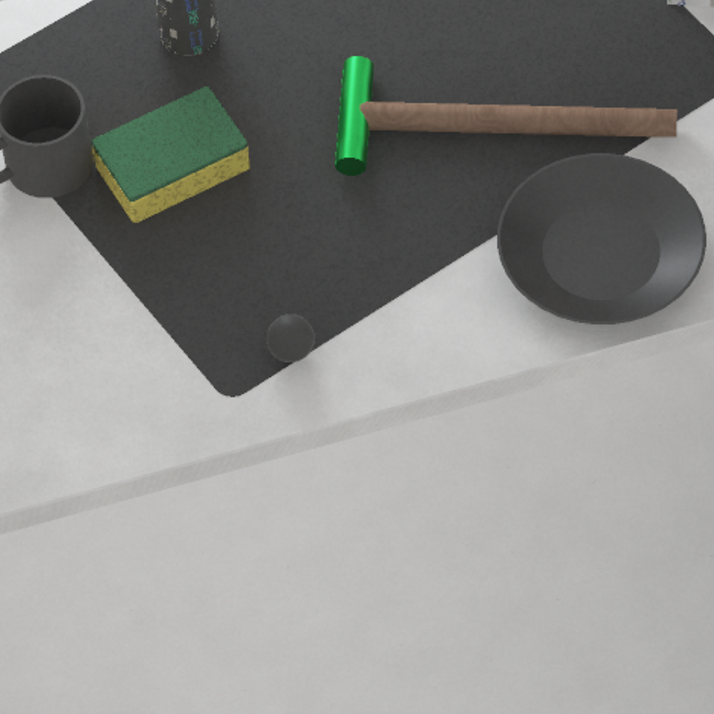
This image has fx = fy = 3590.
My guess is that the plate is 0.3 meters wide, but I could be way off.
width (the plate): 0.17 meters.
